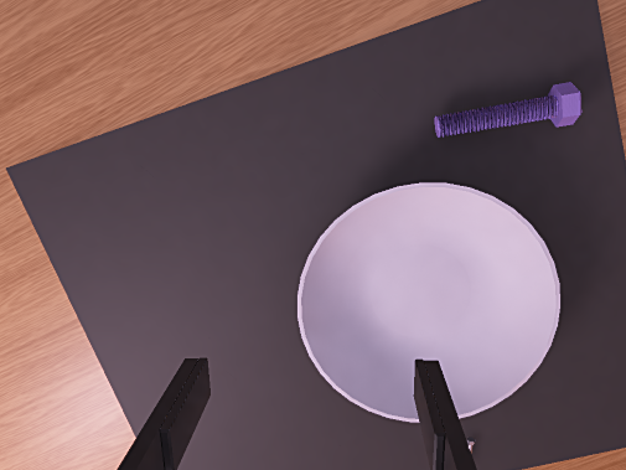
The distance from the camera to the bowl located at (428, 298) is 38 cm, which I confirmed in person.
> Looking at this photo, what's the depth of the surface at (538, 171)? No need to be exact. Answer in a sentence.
Measured from the camera, the surface at (538, 171) is 35 cm away.
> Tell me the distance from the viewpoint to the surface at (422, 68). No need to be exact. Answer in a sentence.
The distance between the lens and the surface at (422, 68) is 34 cm.
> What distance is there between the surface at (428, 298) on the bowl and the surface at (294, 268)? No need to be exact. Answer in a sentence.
The straight-line distance between the surface at (428, 298) on the bowl and the surface at (294, 268) is 11 cm.
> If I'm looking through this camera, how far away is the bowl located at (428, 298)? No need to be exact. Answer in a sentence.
Seen from the camera, the bowl located at (428, 298) lies at a depth of 38 cm.
